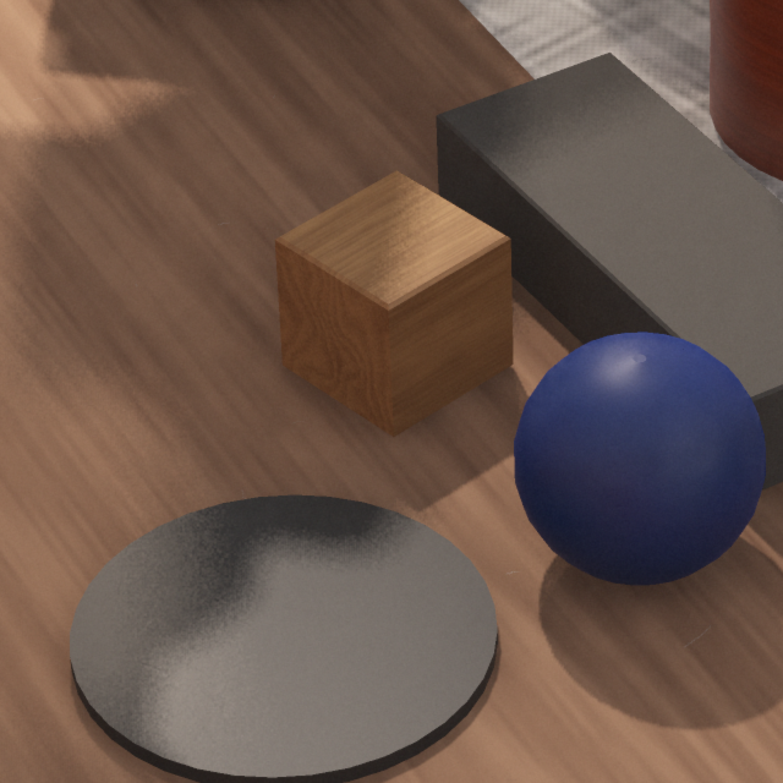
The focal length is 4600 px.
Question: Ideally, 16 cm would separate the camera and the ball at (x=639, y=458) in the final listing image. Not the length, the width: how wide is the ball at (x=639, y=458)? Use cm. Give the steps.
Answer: Distance from the camera ≈ 102.2 cm
Edges: (514, 459), (765, 459)
Size in pixels = 765 - 514 = 251 px
True size = distance from the camera × size in pixels / focal length = 102.2 × 251 / 4600 = 5.6 cm
